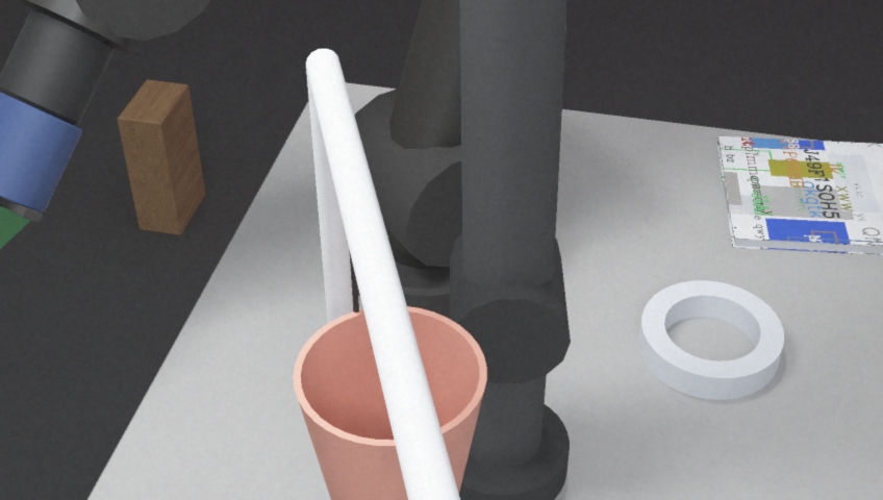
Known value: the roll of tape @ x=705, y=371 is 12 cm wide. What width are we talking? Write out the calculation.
Real size = 12.0 cm (as stated)
So the width is 12.0 cm.
